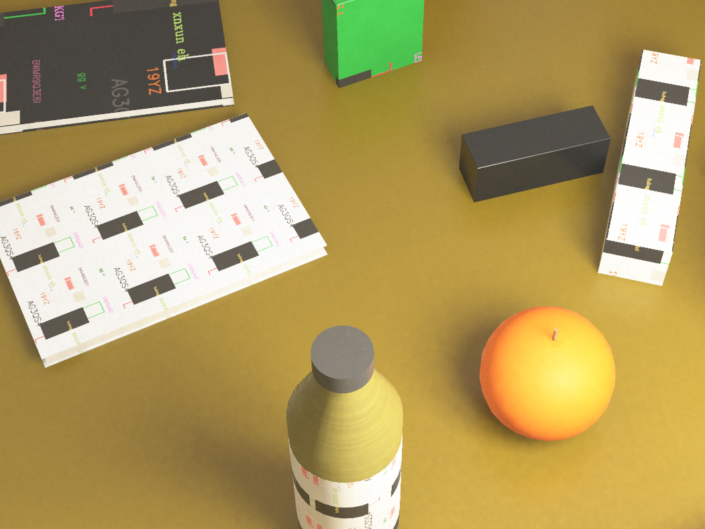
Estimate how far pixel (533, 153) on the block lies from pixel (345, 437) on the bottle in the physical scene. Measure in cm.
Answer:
32.9 centimetres
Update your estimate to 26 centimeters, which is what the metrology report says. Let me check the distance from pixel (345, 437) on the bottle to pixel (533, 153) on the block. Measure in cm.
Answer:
26 centimetres
